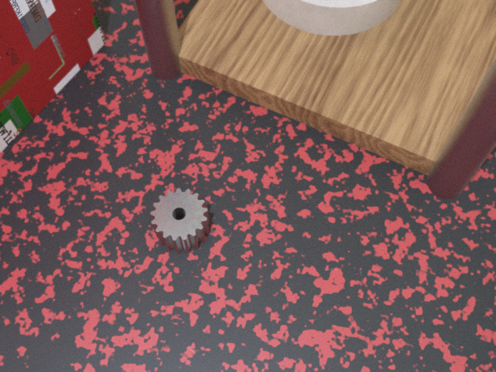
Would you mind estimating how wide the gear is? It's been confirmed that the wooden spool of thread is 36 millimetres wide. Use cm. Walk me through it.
Depth: about 30.4 cm
Opposite edges: (154, 230), (207, 211)
Apparent span = sqrt((207 - 154)^2 + (230 - 211)^2) = 56 px
Focal length: about 600 px
Physical span = depth * apparent span / focal length = 30.4 * 56 / 600 = 2.8 cm
